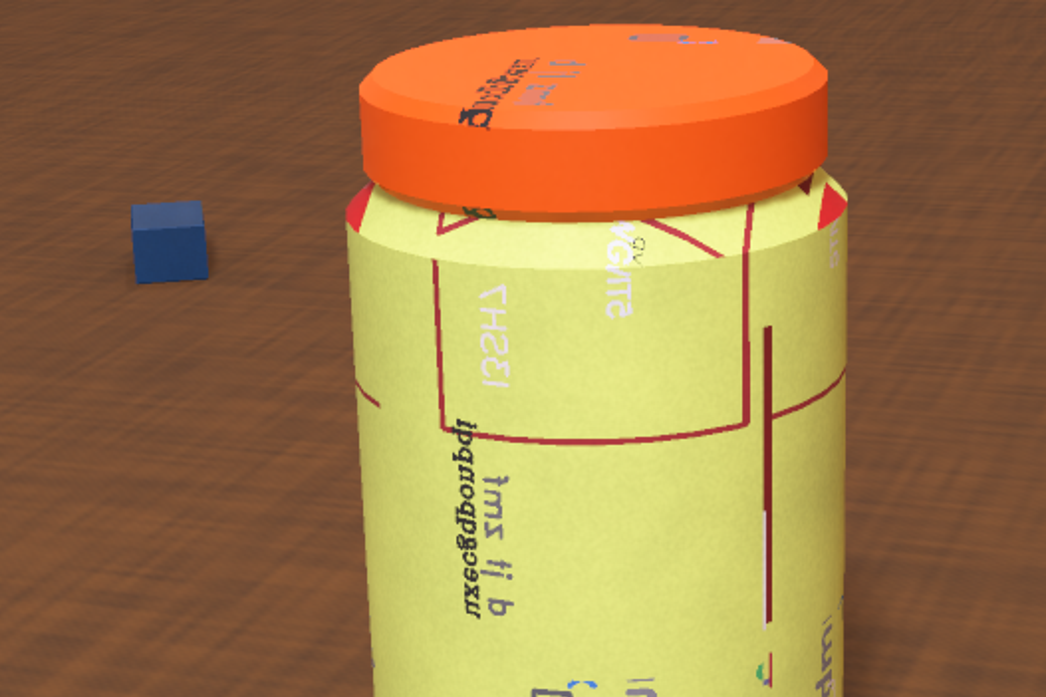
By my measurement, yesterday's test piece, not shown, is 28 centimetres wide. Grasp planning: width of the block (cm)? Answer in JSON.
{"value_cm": 2.1}

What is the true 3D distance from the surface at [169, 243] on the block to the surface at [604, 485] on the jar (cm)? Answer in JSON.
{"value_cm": 42.7}

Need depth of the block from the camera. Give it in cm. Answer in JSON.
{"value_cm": 75.5}

